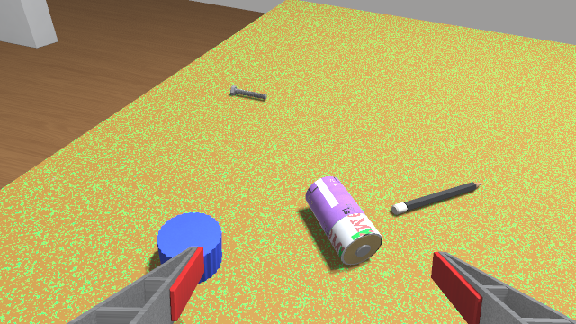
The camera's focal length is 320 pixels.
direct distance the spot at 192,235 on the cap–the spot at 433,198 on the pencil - 17 centimetres.
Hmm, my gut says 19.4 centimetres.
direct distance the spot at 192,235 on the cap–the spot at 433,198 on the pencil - 17 centimetres.
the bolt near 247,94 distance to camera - 34.2 centimetres.
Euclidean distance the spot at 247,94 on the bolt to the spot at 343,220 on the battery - 21.1 centimetres.
